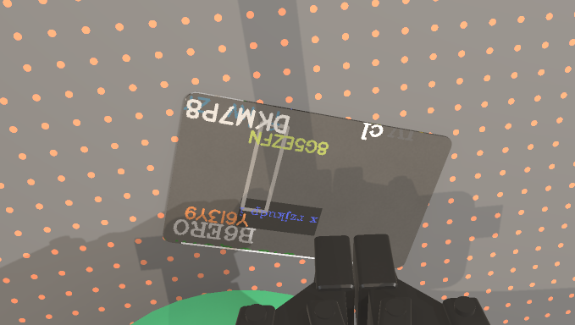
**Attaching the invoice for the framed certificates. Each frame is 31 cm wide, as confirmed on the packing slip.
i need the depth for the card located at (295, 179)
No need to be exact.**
19 cm

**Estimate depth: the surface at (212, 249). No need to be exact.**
20 cm

